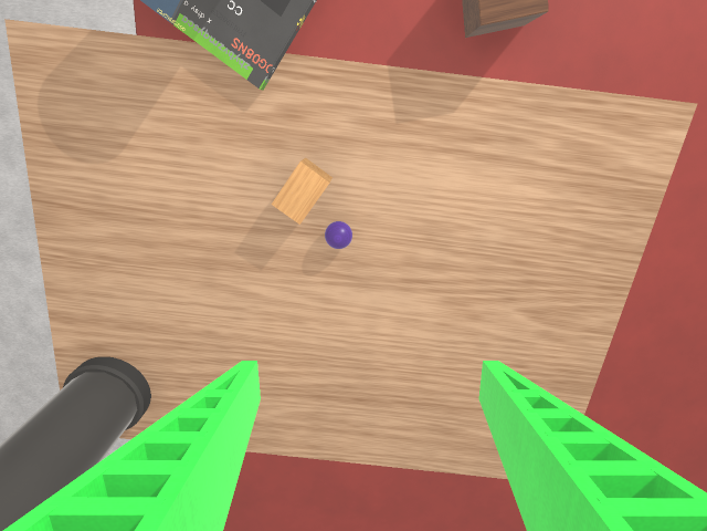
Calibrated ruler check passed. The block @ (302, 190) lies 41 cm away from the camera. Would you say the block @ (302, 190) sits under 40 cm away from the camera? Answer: No
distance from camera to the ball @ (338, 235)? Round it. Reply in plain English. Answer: The ball @ (338, 235) has a depth from the camera of 44 cm.
